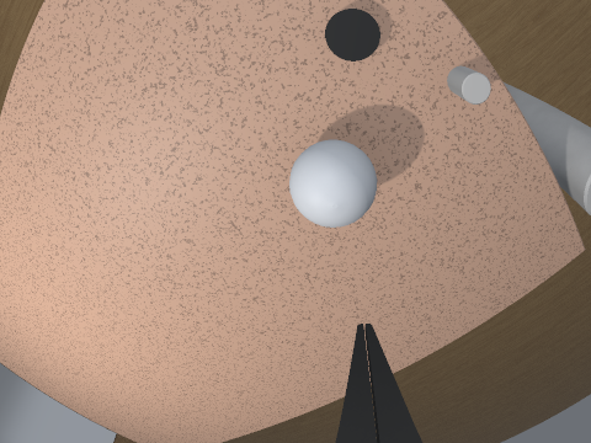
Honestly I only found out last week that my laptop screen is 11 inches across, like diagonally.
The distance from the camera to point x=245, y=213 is 13.4 inches.
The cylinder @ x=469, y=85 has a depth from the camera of 8.8 inches.
